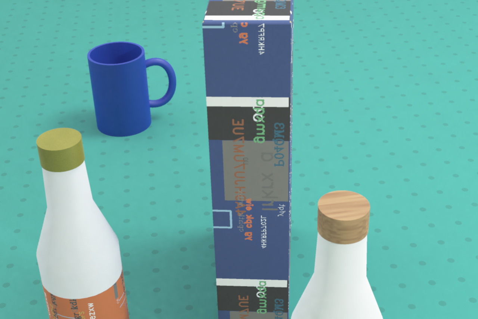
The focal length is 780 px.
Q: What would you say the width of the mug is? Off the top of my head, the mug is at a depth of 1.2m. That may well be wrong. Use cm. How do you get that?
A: Distance from the camera ≈ 97.7 cm
Endpoints: (92, 93), (175, 81)
Size in the image = √((175 - 92)² + (93 - 81)²) = 84 px
Real size = distance from the camera × size in the image / focal length = 97.7 × 84 / 780 = 10.5 cm
